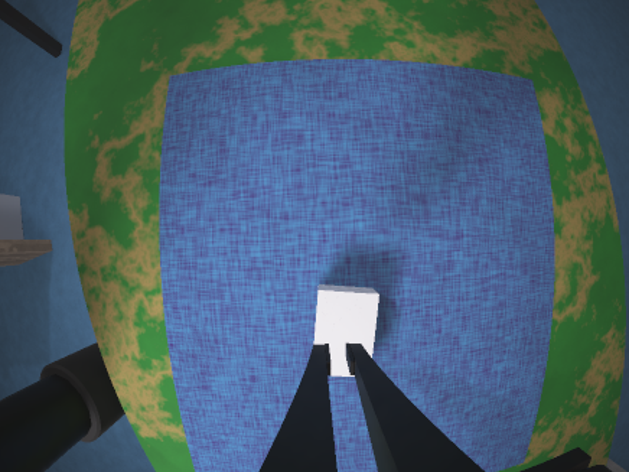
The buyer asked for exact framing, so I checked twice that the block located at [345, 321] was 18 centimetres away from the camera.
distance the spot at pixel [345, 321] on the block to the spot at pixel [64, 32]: 178.1 centimetres
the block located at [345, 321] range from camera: 18 centimetres
